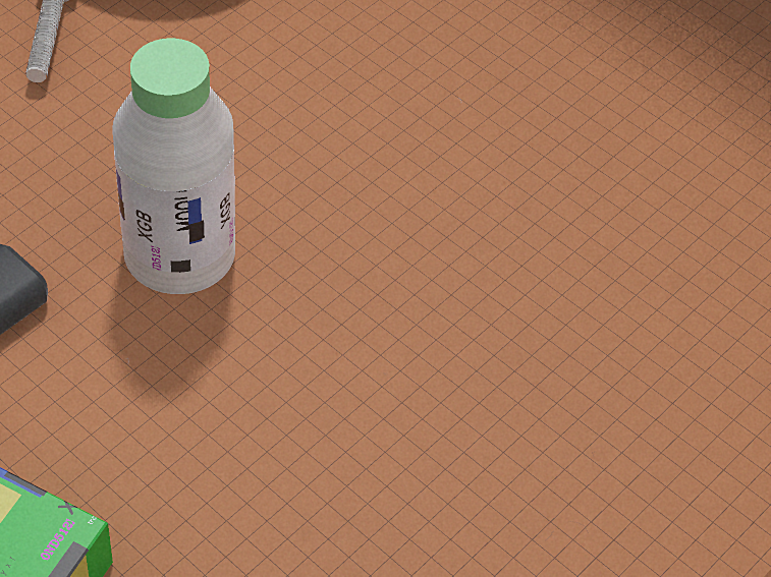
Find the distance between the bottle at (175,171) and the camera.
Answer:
about 71.5 cm
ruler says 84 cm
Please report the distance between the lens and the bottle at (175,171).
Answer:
84 cm
